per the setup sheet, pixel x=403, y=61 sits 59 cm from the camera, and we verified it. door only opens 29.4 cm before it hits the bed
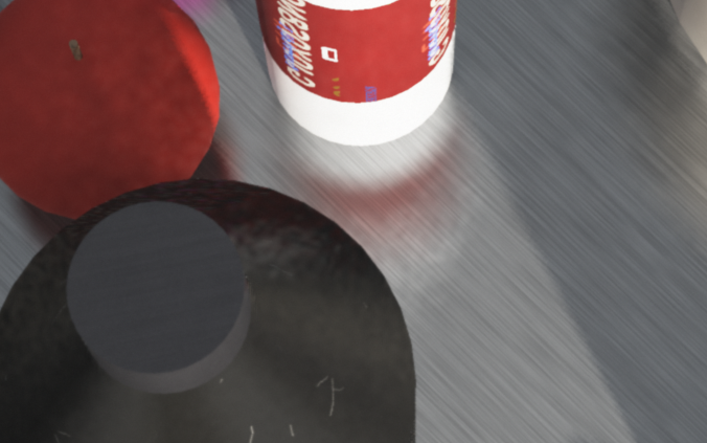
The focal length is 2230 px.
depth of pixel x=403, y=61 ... 59 cm
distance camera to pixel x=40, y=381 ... 38.4 cm
